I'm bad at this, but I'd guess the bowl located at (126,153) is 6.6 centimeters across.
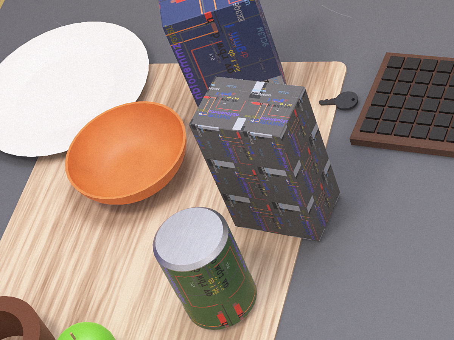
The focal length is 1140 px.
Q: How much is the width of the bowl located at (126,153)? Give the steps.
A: Depth ≈ 125.3 cm
Endpoints: (73, 186), (182, 121)
Apparent size = √((182 - 73)² + (186 - 121)²) = 127 px
Physical size = depth × apparent size / focal length = 125.3 × 127 / 1140 = 14.0 cm
